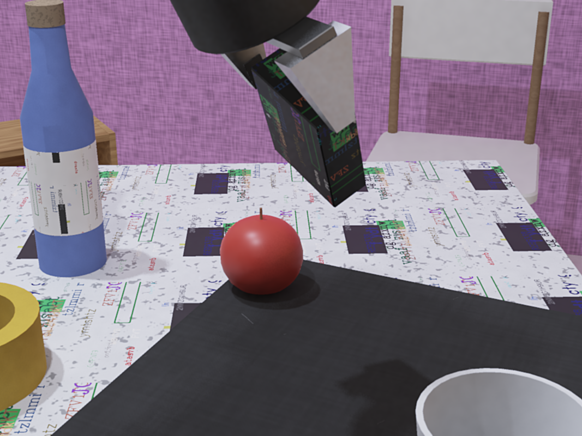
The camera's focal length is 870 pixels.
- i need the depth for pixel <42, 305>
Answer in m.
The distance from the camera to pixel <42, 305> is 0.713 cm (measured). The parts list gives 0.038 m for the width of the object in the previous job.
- It looks closer to 0.713 m, so I'd double-check that 0.713 cm.
